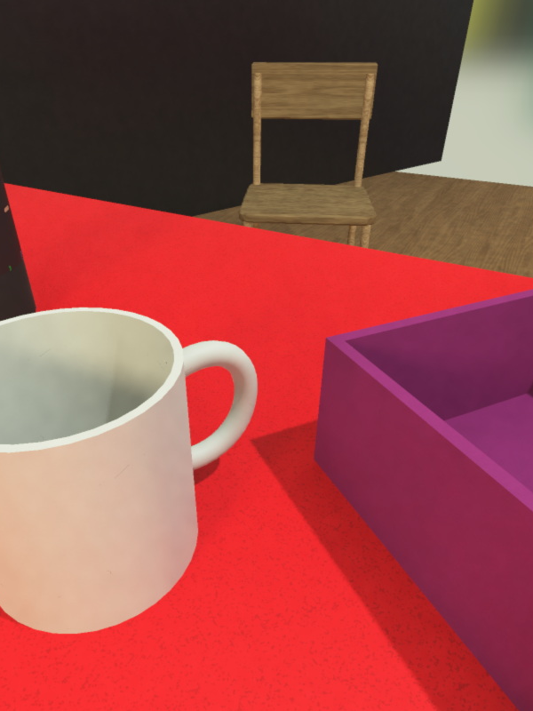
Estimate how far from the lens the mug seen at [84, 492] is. Roughly 0.134 m from the viewpoint.
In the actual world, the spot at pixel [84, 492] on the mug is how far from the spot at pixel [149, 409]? Straight line: 0.029 m.
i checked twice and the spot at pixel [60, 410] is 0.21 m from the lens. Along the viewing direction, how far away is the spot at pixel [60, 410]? 0.21 m, going by the figure you gave.
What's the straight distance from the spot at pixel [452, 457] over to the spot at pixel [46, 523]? 0.122 m
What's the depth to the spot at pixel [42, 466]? The depth is 0.127 m.
